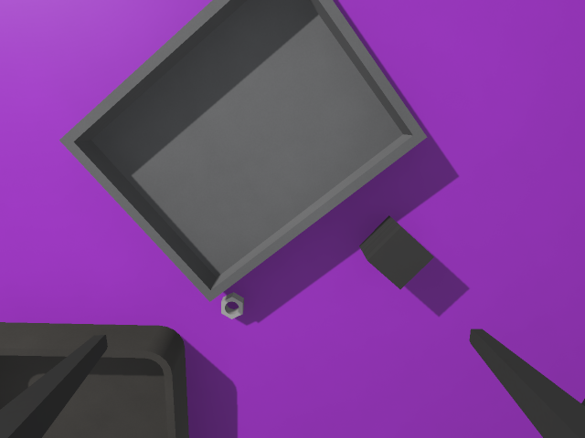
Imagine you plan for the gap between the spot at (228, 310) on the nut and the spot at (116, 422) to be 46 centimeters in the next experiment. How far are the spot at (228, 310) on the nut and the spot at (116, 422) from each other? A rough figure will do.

11 centimeters.

